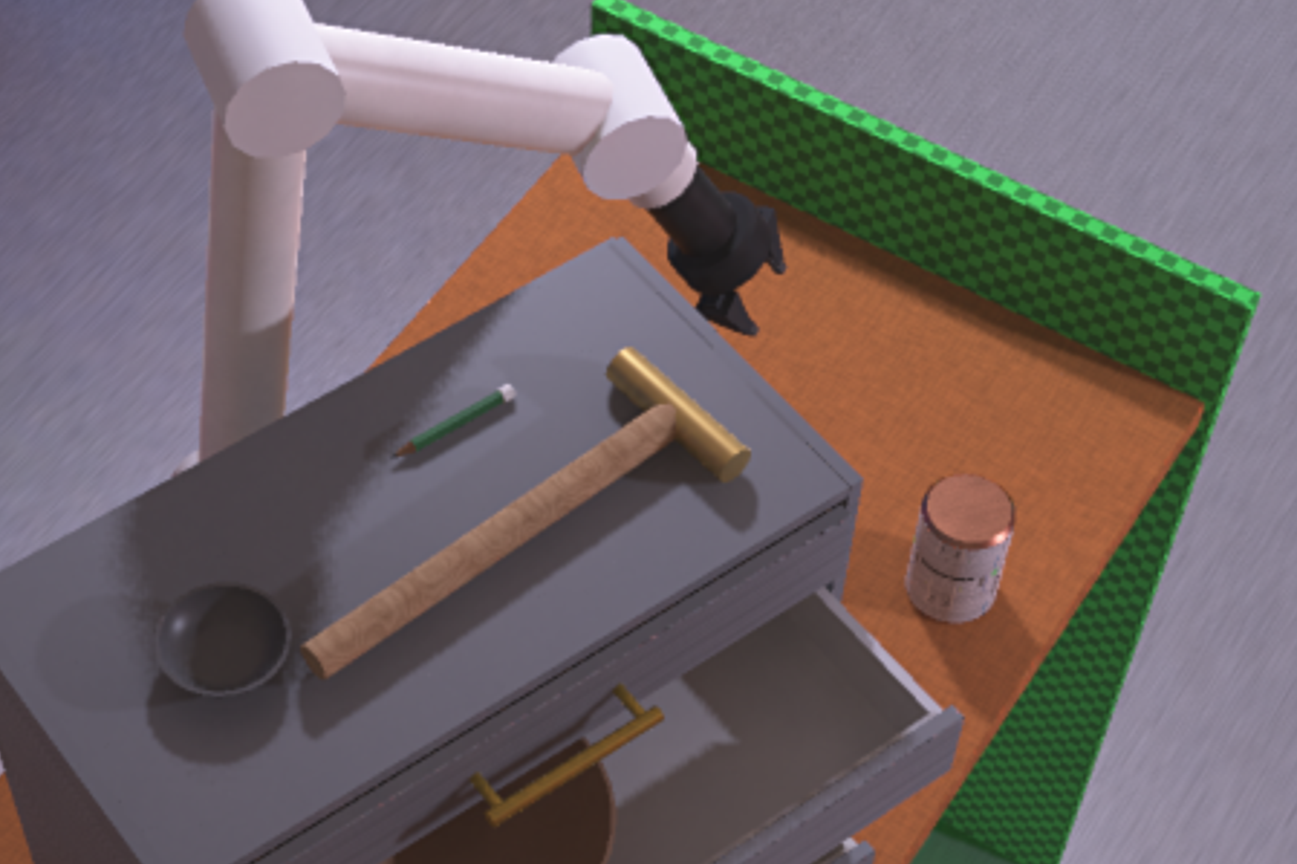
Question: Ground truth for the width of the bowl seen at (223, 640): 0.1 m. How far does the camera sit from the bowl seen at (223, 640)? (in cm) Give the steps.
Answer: True size = 10.0 cm (as stated)
Edges: (178, 684), (268, 594)
Apparent size = sqrt((268 - 178)^2 + (684 - 594)^2) = 127 px
Focal length: about 2620 px
Depth = focal length * true size / apparent size = 2620 * 10.0 / 127 = 206.3 cm
